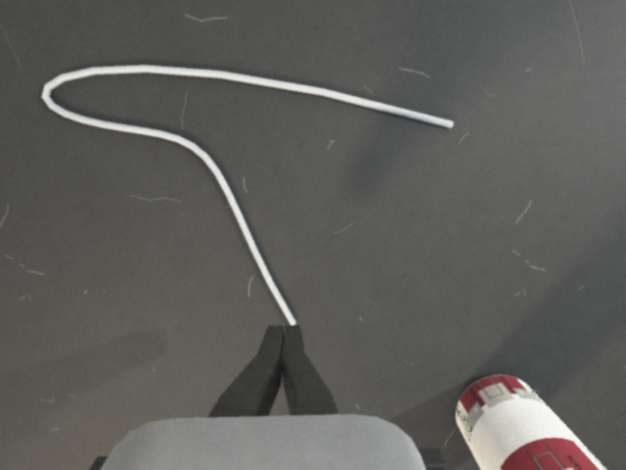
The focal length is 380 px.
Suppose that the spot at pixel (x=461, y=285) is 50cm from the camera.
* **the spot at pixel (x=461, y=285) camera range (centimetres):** 50
